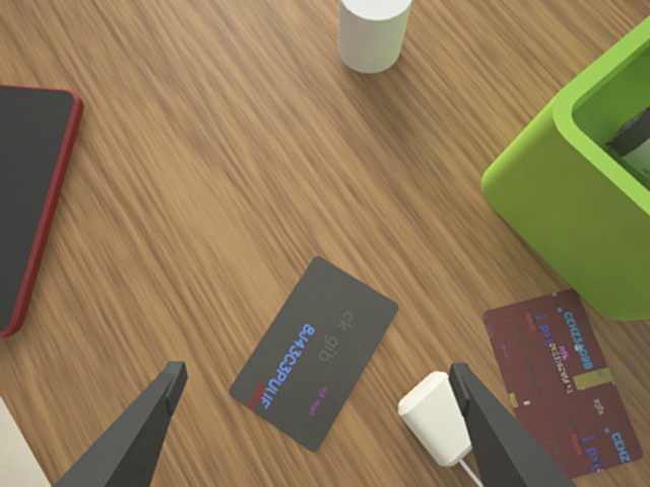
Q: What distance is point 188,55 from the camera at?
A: 24.8 cm
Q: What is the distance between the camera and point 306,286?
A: 21 cm
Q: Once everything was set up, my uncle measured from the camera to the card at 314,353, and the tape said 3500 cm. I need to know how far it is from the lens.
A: That 3500 cm doesn't fit this picture. I'd estimate 20.2 cm.
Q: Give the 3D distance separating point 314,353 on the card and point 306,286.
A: 3.5 cm
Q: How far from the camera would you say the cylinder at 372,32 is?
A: 21.1 cm
